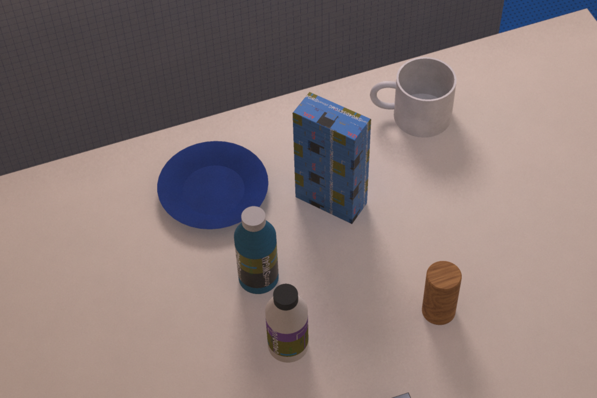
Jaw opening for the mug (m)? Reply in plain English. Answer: The span of the mug from edge to edge is 0.11 metres.
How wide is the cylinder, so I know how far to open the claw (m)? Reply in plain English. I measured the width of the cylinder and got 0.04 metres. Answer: The cylinder has a width of 0.04 metres.
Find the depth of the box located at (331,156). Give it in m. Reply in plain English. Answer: The camera sees the box located at (331,156) at a depth of 1.38 metres.
